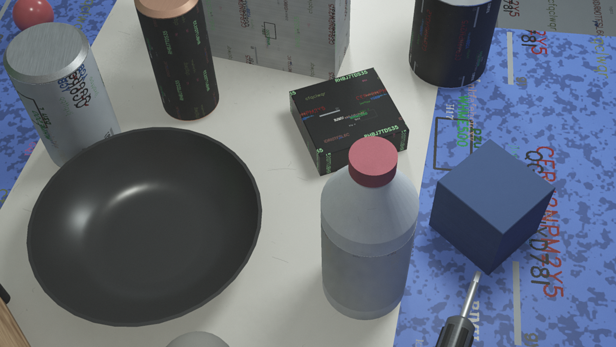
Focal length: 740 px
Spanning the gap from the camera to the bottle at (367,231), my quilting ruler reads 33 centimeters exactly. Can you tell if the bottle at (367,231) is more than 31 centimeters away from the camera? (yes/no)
yes

